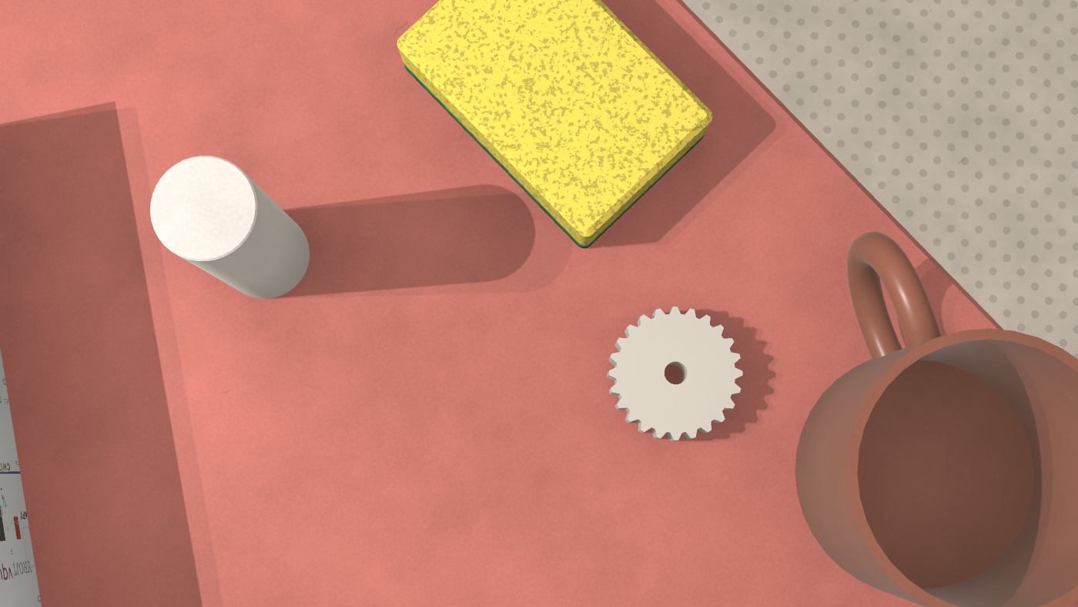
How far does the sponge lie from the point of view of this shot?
443 mm.
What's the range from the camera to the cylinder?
379 mm.
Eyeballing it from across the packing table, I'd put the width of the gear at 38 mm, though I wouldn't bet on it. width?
39 mm.
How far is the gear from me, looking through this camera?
447 mm.
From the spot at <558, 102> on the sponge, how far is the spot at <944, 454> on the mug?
170 mm.
